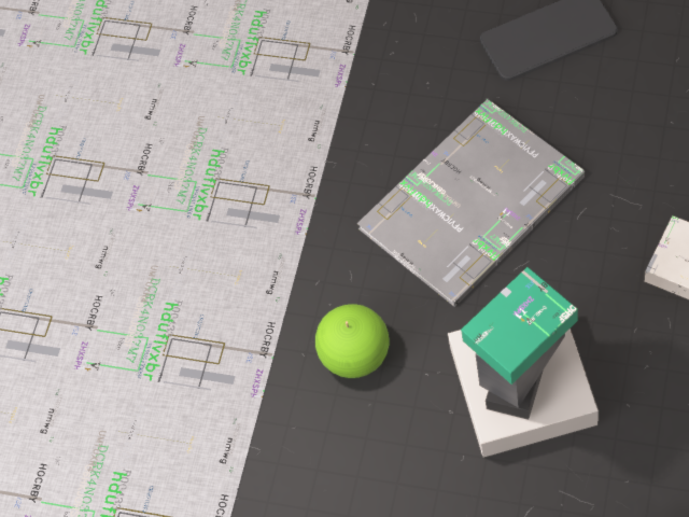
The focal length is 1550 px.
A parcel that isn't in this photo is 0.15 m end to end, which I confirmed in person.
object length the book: 0.21 m
